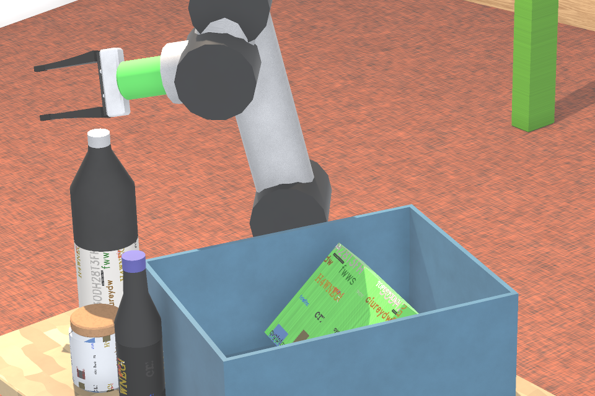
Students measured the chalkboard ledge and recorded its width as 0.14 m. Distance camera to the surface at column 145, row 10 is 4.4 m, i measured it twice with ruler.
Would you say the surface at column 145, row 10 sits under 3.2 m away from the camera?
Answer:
No.
